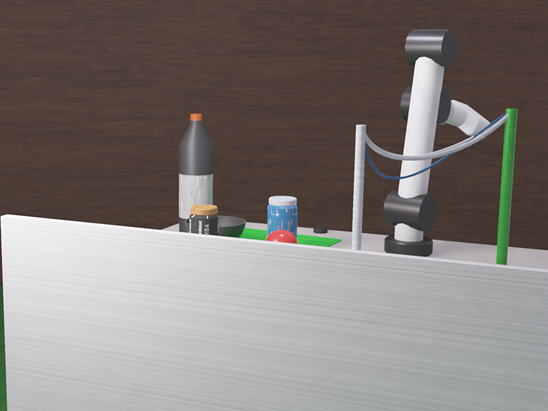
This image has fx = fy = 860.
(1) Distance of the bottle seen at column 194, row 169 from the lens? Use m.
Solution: That's 2.22 m.
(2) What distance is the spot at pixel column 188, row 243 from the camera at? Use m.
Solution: Depth: 1.55 m.
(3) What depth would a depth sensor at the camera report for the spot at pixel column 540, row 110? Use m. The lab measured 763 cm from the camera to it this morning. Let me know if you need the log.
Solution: It's 7.63 m away.
